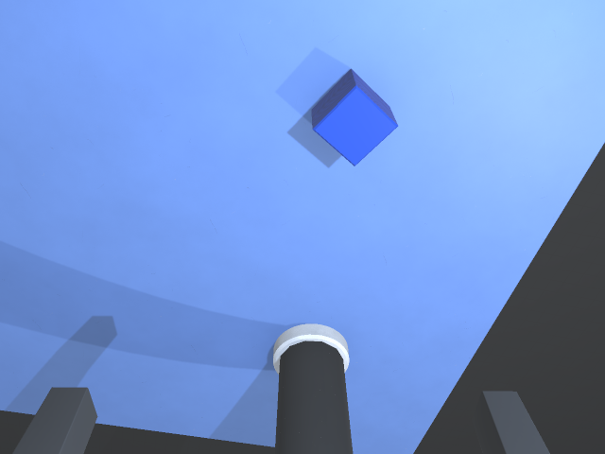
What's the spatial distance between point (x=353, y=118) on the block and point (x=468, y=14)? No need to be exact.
Around 5 inches

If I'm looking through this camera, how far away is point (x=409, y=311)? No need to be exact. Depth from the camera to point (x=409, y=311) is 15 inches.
15 inches

